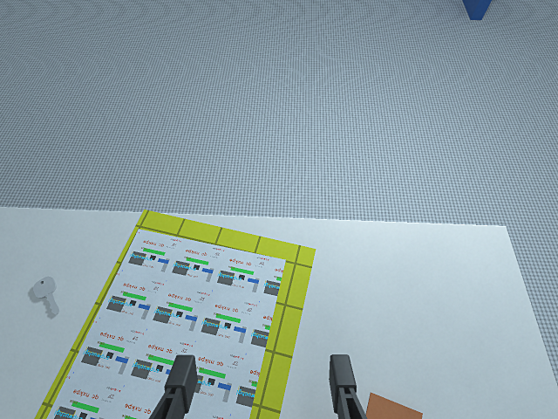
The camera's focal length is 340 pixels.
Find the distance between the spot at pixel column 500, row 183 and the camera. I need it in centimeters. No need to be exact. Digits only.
130
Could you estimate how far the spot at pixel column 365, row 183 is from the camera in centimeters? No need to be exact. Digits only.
130
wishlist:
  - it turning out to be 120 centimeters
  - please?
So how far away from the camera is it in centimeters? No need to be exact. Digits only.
130
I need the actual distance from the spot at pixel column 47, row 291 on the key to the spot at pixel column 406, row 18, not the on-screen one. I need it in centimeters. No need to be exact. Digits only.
208
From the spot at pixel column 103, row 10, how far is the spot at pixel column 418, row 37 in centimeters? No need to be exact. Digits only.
175
